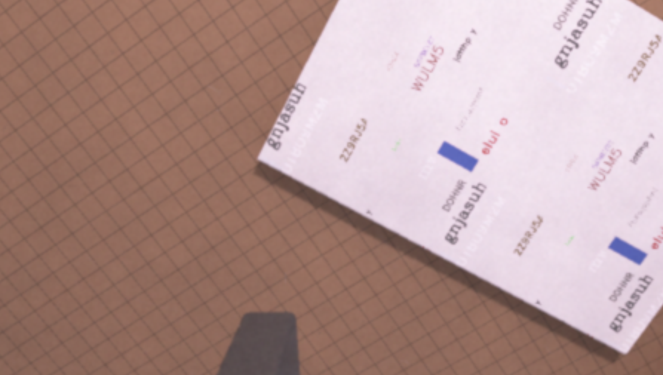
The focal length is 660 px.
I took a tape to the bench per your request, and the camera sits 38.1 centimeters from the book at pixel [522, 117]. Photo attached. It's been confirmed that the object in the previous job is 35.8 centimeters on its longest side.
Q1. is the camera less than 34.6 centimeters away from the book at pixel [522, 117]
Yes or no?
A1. No.

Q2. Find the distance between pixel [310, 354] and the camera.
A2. Approximately 45.2 centimeters.

